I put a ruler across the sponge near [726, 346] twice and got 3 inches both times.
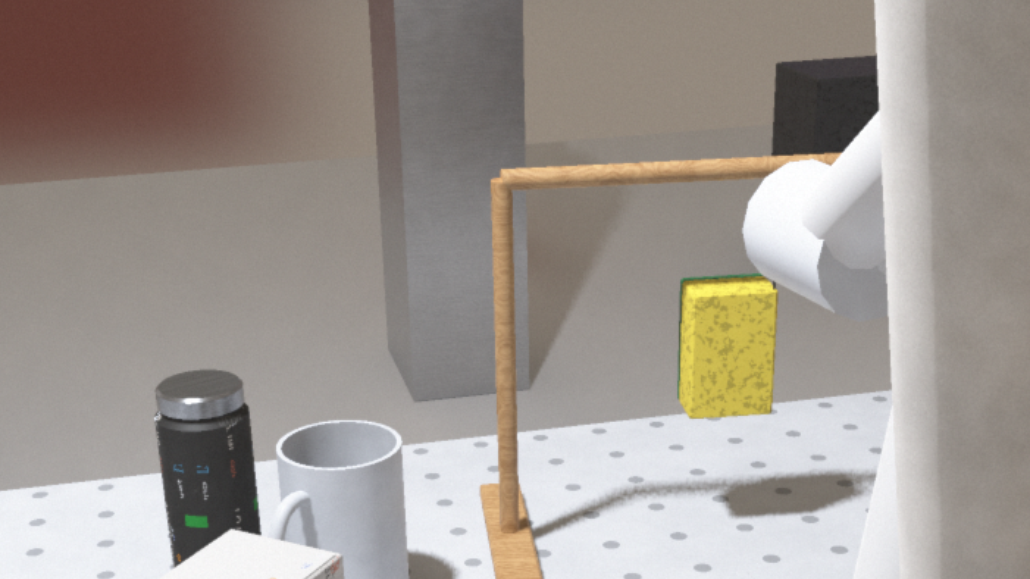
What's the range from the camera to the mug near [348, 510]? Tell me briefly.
The depth is 44.5 inches.
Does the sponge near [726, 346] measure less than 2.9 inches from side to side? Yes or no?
No
